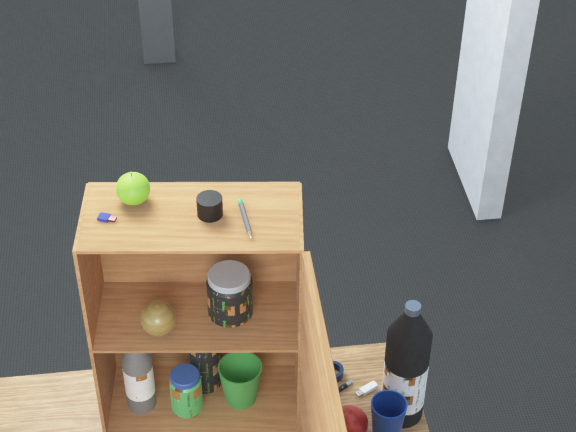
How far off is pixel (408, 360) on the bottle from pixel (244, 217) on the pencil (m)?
Just about 0.44m.
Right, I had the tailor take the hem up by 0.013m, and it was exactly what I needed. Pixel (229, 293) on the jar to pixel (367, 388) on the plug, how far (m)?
Roughly 0.44m.
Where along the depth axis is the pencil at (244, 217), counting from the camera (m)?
I'd estimate 1.89m.
